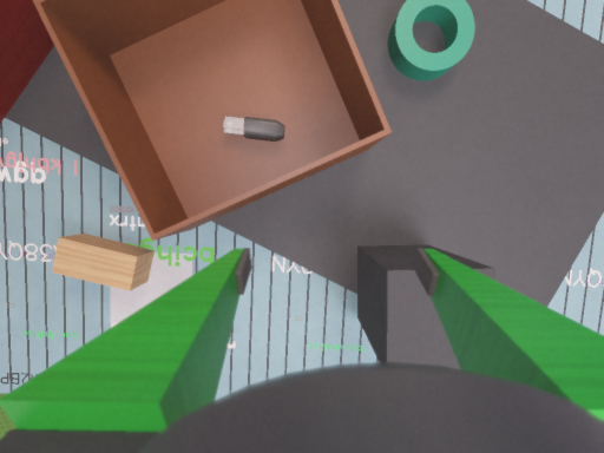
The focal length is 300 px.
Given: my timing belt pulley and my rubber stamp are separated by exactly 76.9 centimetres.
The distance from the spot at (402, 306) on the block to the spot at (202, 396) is 12.2 centimetres.
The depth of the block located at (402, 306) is 16.2 centimetres.
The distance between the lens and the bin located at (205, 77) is 22.9 centimetres.
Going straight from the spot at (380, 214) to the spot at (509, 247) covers 10.8 centimetres.
